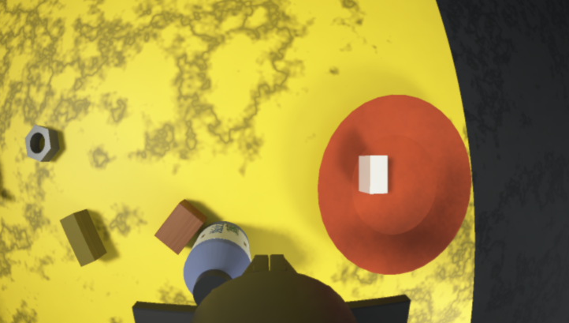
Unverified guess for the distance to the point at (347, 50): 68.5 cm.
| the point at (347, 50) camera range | 34.1 cm |
